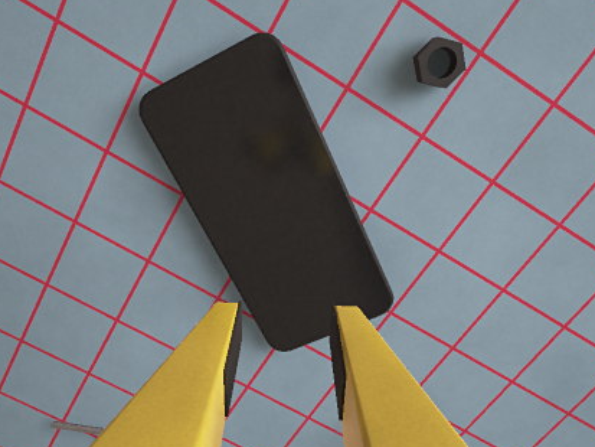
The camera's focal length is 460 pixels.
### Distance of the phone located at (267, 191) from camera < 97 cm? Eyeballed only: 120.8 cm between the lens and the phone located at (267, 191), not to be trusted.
Yes

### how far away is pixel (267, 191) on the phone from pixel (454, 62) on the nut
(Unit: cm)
~10.3 cm

